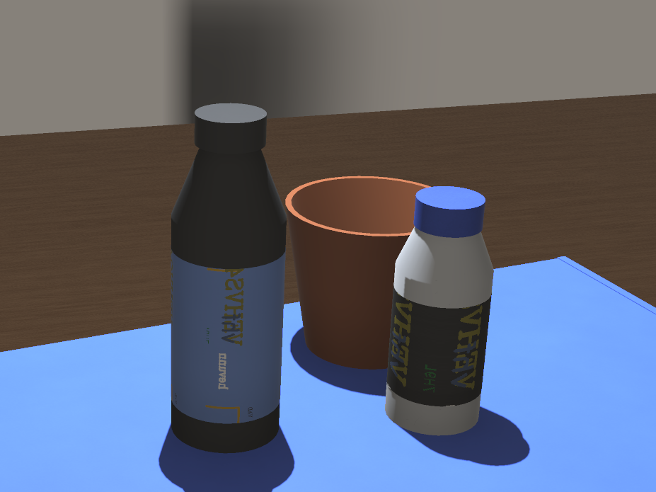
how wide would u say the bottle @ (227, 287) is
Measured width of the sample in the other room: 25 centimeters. roughly 4.8 centimeters
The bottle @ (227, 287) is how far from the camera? roughly 52.8 centimeters
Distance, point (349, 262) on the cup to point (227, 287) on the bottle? roughly 9.7 centimeters
